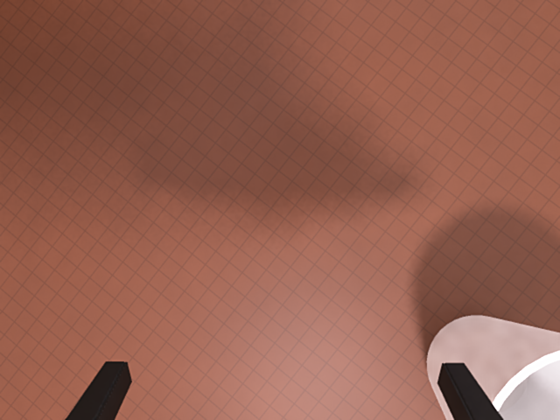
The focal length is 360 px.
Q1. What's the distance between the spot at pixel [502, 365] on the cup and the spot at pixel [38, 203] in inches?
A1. Looks like 11.1in.

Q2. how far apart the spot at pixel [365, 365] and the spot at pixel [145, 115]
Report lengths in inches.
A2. 8.6in

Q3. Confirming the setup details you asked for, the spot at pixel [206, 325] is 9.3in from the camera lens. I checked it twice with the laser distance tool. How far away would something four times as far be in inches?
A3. Going by the figure you gave, it's 37.2in.

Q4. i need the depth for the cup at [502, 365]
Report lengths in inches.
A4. 5.8in.

